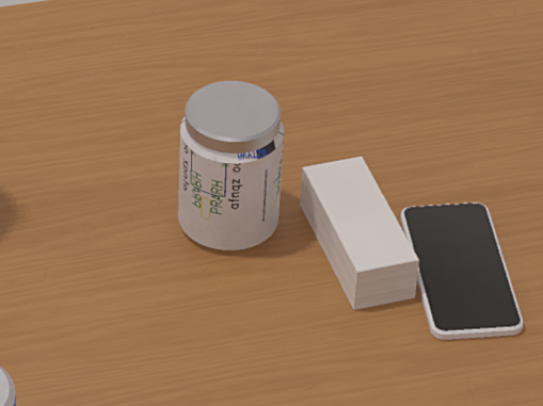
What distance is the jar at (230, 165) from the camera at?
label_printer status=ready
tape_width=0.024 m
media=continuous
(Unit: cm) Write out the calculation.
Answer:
Real size ≈ 12.7 cm
Endpoints: (228, 250), (233, 81)
Size in pixels = √((233 − 228)² + (250 − 81)²) = 169 px
Focal length ≈ 2520 px
Depth = focal length × real size / size in pixels = 2520 × 12.7 / 169 = 189.4 cm
